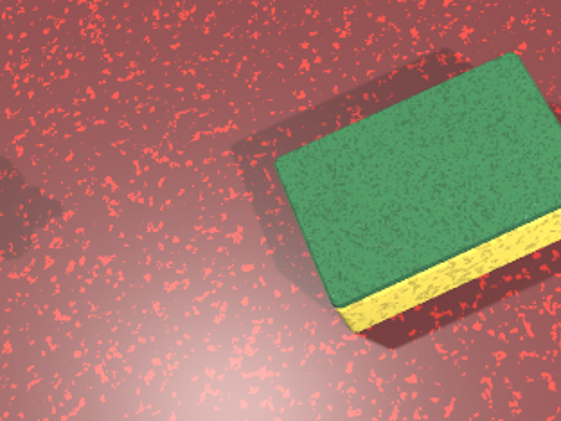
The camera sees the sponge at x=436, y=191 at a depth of 303 mm.
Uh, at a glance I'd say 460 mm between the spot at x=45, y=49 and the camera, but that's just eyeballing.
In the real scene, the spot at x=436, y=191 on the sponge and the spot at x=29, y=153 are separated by 188 mm, point to point.
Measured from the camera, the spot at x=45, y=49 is 426 mm away.
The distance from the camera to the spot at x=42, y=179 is 395 mm.
